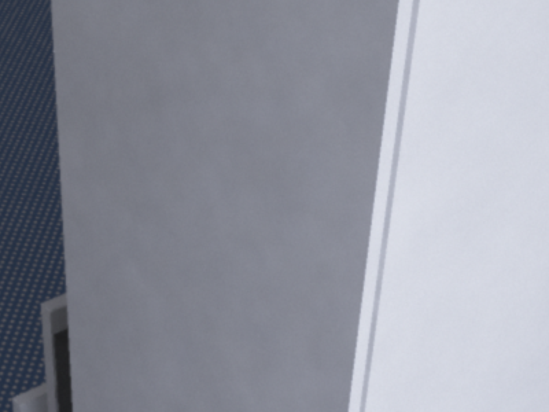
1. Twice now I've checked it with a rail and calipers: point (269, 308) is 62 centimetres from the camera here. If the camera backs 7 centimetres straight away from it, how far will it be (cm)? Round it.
That comes to 69 centimetres.
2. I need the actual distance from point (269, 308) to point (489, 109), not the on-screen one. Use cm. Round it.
15 centimetres
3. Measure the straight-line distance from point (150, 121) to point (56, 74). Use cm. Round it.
I get 9 centimetres.
